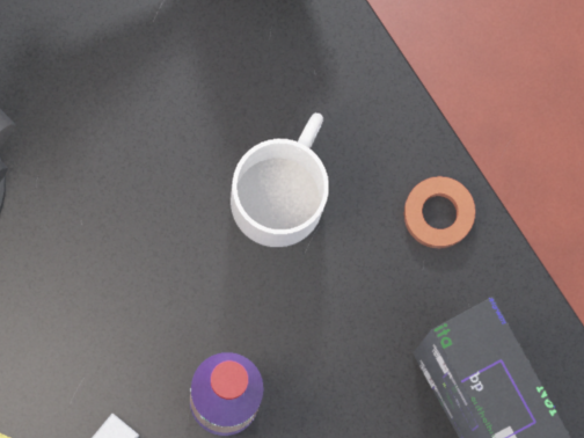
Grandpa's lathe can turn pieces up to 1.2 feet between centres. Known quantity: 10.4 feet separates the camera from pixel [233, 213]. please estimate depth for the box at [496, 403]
9.7 feet.

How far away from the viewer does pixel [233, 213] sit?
10.4 feet.

